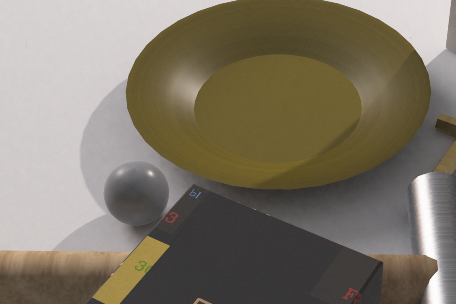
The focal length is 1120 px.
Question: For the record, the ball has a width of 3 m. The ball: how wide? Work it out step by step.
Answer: 3 m can't be right, so I'll go by the picture.
Depth: about 51.1 cm
Endpoints: (103, 192), (169, 192)
Apparent size = 169 - 103 = 66 px
True size = depth * apparent size / focal length = 51.1 * 66 / 1120 = 3.0 cm
